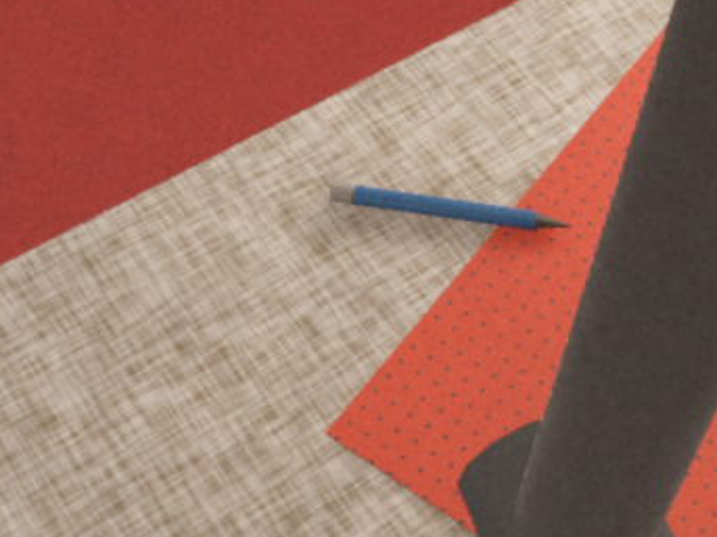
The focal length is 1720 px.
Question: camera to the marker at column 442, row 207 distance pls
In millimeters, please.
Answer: about 979 mm

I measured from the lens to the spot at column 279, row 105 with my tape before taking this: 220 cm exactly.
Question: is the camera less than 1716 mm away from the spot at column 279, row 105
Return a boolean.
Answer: false

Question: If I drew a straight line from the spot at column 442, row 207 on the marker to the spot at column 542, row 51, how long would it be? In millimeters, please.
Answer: about 141 mm

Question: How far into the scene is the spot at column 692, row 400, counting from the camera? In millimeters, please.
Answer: about 593 mm

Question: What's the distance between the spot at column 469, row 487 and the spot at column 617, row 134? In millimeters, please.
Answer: about 328 mm

